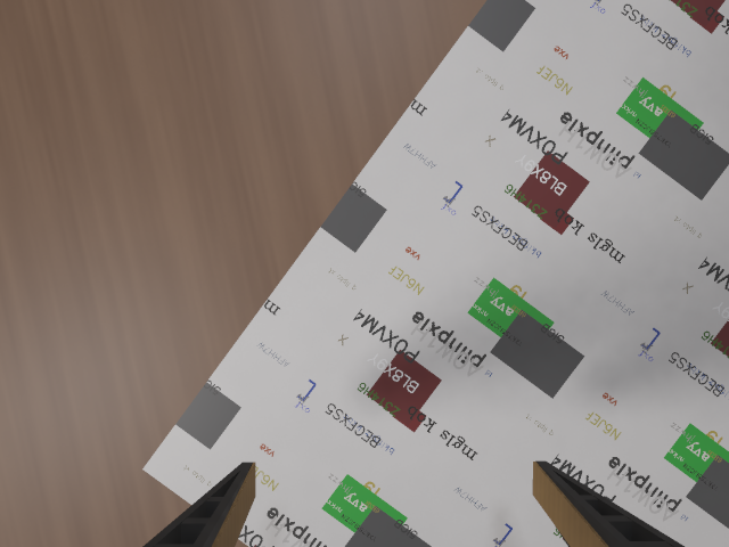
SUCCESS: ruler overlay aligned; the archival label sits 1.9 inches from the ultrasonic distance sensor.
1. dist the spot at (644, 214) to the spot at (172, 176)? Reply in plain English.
The straight-line distance between the spot at (644, 214) and the spot at (172, 176) is 6.4 inches.
